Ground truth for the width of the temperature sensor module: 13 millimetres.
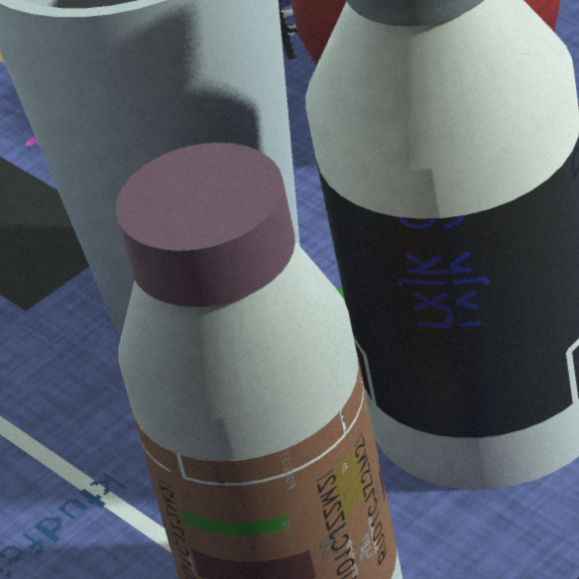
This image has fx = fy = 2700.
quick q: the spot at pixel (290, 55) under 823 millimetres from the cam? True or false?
true
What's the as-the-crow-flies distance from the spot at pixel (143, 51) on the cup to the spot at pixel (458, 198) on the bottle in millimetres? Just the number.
76
